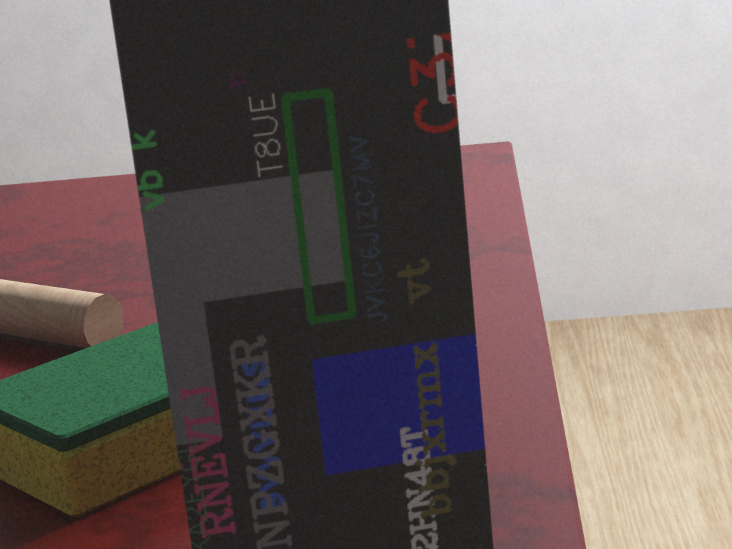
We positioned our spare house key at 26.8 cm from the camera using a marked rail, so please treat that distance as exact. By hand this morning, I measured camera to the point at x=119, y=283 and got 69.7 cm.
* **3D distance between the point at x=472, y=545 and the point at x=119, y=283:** 44.1 cm.
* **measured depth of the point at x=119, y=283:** 69.7 cm.
